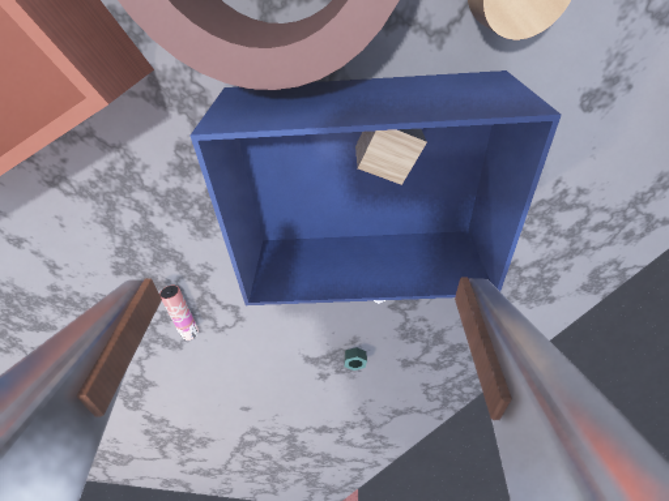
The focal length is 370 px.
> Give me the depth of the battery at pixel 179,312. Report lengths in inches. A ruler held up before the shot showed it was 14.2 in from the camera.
The battery at pixel 179,312 sits 14.2 in from the camera.
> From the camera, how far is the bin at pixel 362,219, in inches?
Measured from the camera, the bin at pixel 362,219 is 12 in away.
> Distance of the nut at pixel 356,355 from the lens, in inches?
The nut at pixel 356,355 is at a depth of 16.5 in.
